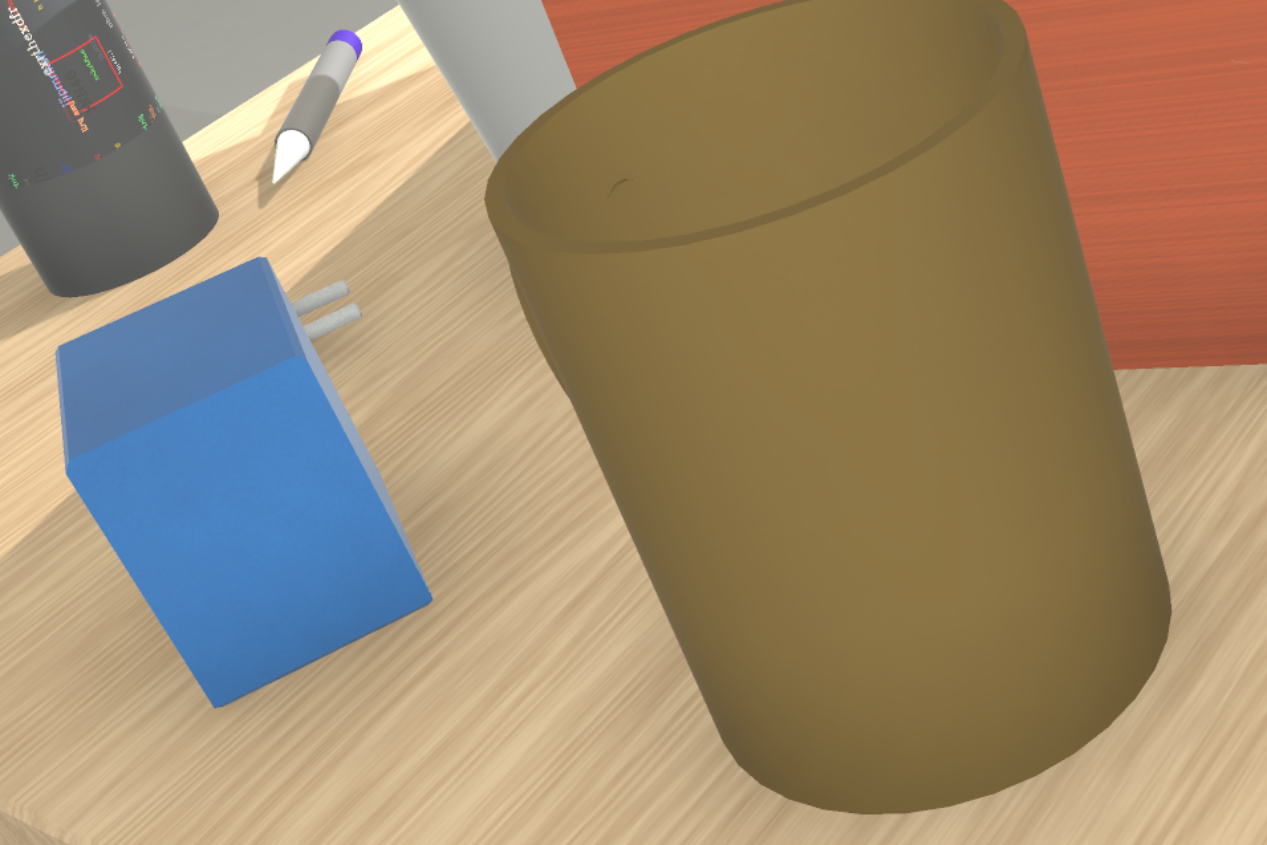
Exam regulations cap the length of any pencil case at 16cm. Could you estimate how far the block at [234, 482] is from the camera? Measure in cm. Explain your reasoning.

Actual span ≈ 5.0 cm
Edges: (110, 541), (352, 420)
Apparent span = sqrt((352 - 110)^2 + (541 - 420)^2) = 271 px
Focal length ≈ 1860 px
Depth = focal length * actual span / apparent span = 1860 * 5.0 / 271 = 34.3 cm
